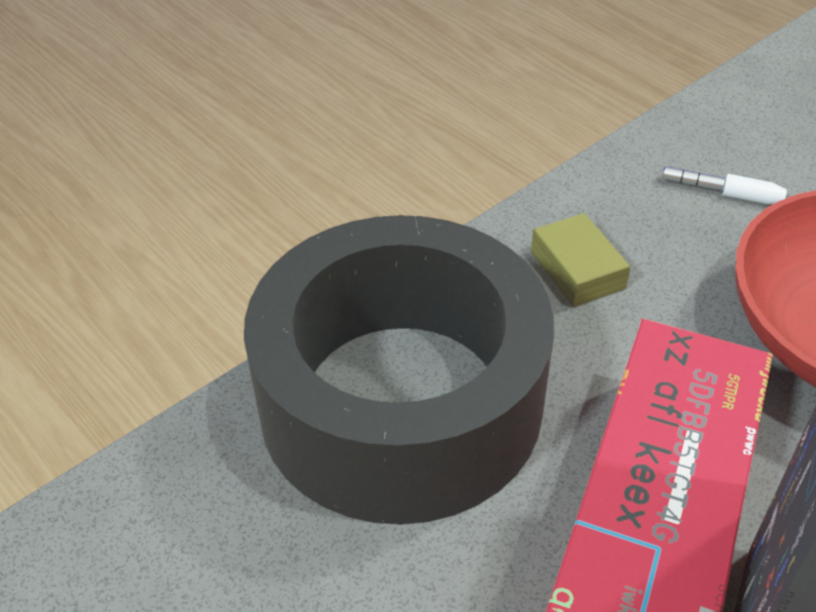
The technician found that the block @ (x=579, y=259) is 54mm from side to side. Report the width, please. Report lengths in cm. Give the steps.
Real span = 5.4 cm (your figure)
Answer: 5.4 cm
